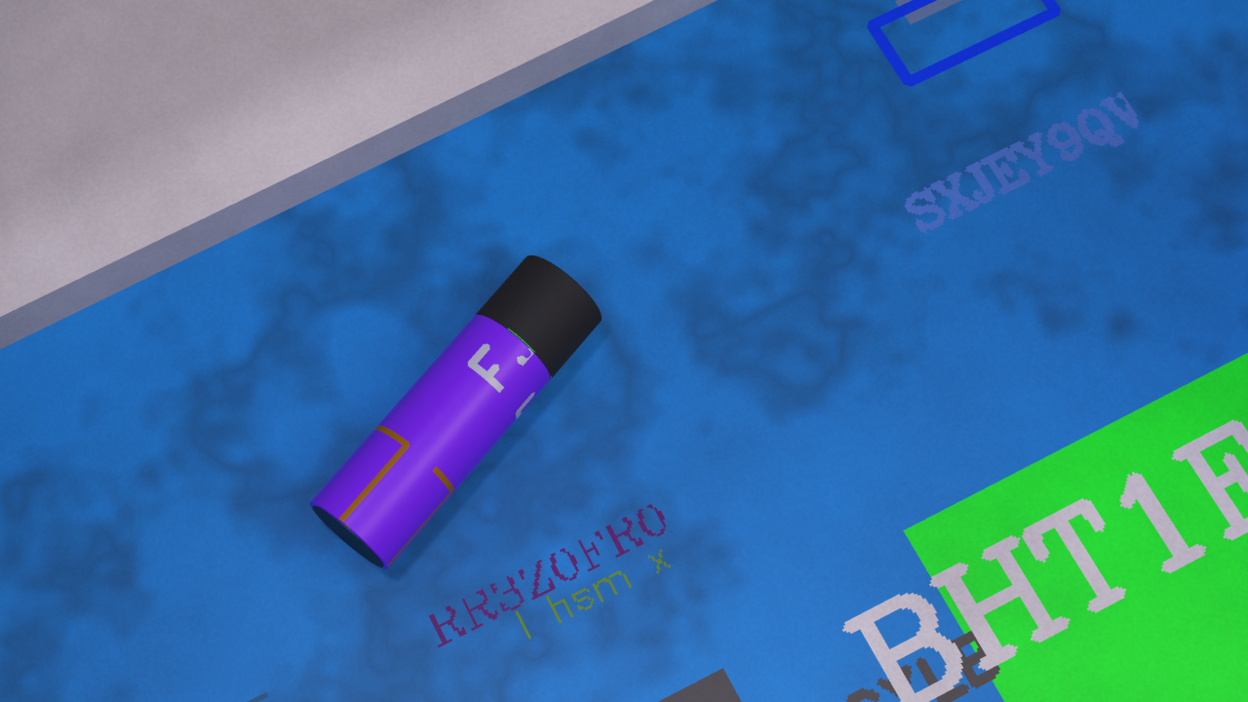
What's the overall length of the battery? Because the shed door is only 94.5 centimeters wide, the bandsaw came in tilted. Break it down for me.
Distance from the camera ≈ 43.0 cm
Opposite edges: (344, 540), (570, 277)
Size in the image = √((570 - 344)² + (540 - 277)²) = 347 px
Focal length ≈ 2100 px
Physical size = distance from the camera × size in the image / focal length = 43.0 × 347 / 2100 = 7.1 cm
